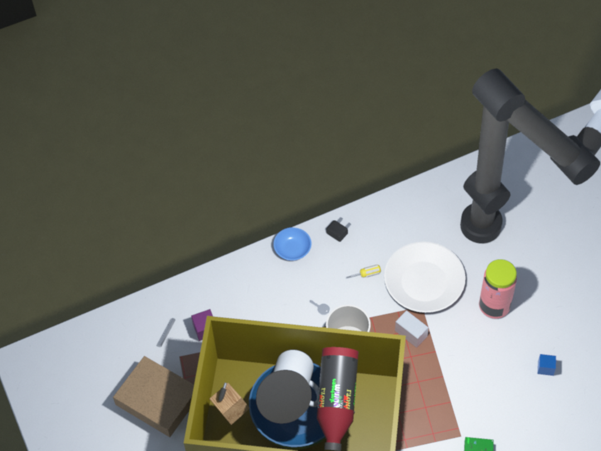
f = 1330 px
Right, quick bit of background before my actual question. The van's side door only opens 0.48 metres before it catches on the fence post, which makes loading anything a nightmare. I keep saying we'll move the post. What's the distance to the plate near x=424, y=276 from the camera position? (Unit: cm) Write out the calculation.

True span ≈ 16.5 cm
Edge pixels: (384, 276), (464, 276)
Span in the image = 464 − 384 = 80 px
Distance = focal length × true span ÷ span in the image = 1330 × 16.5 ÷ 80 = 274.3 cm
